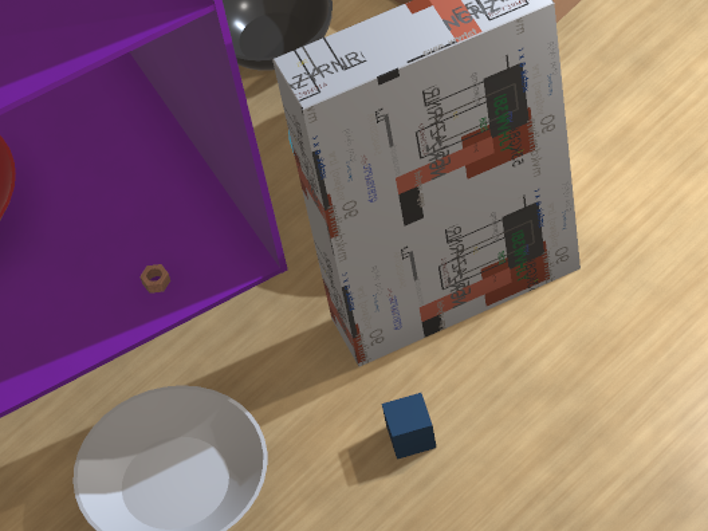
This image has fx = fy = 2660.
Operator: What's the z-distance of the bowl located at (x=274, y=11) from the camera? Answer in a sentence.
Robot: The depth of the bowl located at (x=274, y=11) is 2.21m.
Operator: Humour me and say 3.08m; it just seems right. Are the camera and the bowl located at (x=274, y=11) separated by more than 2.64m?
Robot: no
